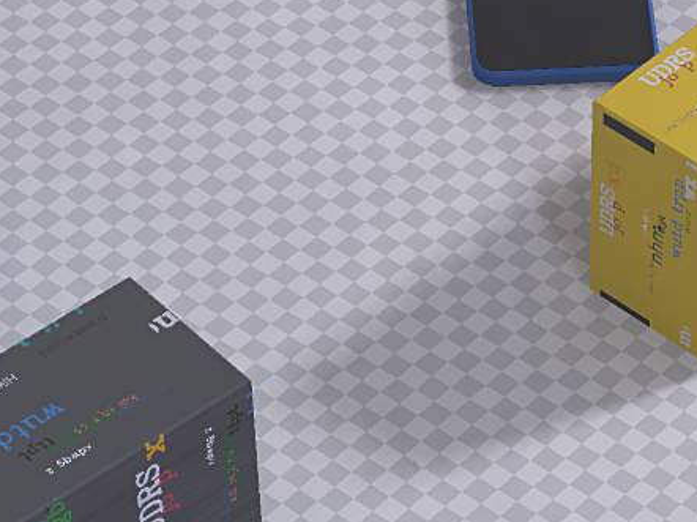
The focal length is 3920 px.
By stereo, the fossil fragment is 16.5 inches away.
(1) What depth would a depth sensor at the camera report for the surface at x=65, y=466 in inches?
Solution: It's 41.8 inches away.
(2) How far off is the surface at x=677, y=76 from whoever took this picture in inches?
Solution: Looks like 56.7 inches.
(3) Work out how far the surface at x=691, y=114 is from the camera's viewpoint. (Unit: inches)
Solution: 56.1 inches, roughly.
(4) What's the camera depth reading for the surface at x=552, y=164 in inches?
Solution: About 61.1 inches from the camera.
